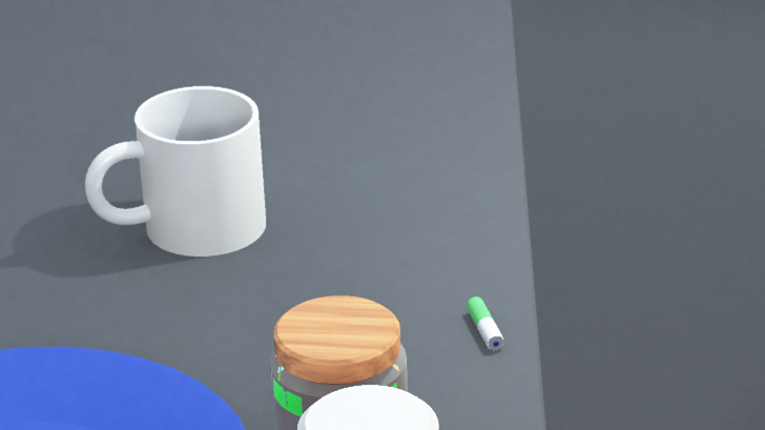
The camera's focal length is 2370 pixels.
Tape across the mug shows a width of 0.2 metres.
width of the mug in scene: 0.2 metres
